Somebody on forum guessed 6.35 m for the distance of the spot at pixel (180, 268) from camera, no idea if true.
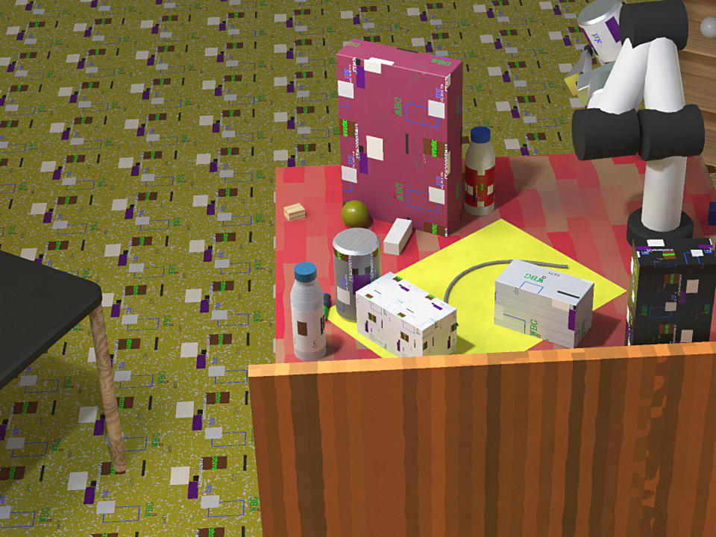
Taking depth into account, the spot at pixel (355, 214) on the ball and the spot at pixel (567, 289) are 0.4 m apart.
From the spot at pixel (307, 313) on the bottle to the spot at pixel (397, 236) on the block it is 0.3 m.
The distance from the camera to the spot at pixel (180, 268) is 3.9 m.
